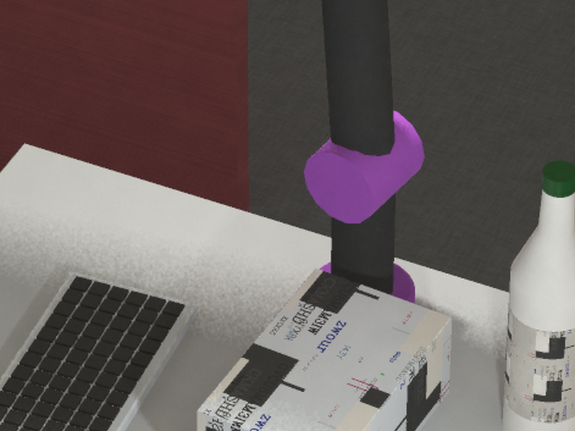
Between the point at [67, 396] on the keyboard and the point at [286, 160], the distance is 1.72m.
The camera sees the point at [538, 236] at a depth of 3.28m.
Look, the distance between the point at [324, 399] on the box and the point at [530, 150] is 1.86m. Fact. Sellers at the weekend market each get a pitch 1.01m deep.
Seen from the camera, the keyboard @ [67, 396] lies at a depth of 3.43m.
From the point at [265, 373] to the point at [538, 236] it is 0.28m.
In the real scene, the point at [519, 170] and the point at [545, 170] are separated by 1.87m, point to point.
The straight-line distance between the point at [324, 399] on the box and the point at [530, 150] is 1.86m.
